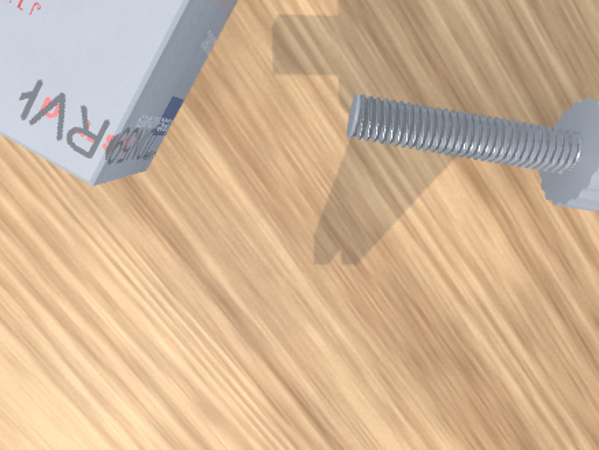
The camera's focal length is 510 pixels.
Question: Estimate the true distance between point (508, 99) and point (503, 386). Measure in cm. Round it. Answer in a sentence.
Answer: They're about 9 centimeters apart.

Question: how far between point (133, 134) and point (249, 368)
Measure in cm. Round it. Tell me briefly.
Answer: 9 centimeters or so.

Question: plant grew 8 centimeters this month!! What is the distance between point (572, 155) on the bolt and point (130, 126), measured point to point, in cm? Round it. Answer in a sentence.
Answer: It's about 11 centimeters.

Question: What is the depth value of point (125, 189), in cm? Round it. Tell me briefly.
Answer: About 15 centimeters from the camera.

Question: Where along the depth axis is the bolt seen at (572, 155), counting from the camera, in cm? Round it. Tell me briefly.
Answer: Estimated at 14 centimeters.

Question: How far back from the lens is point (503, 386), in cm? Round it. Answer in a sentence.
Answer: It's about 17 centimeters away.

